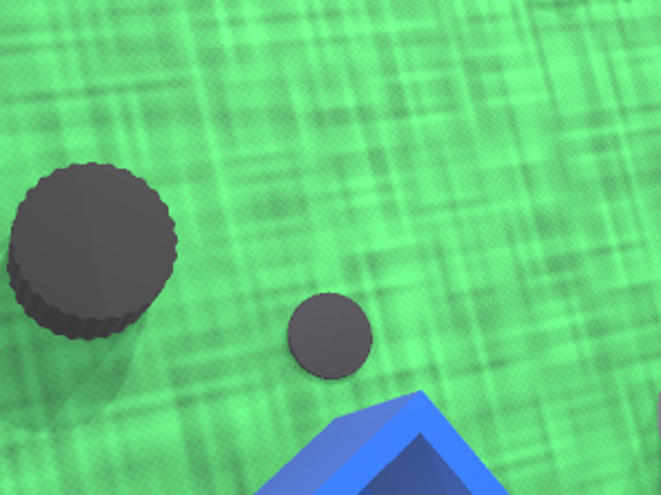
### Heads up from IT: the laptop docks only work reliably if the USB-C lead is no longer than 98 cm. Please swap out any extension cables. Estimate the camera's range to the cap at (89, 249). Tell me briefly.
27.5 cm, roughly.

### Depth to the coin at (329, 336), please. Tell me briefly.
Looks like 31.9 cm.

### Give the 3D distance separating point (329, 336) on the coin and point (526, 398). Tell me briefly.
My estimate is 6.7 cm.

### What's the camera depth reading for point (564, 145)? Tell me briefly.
The depth is 36.4 cm.

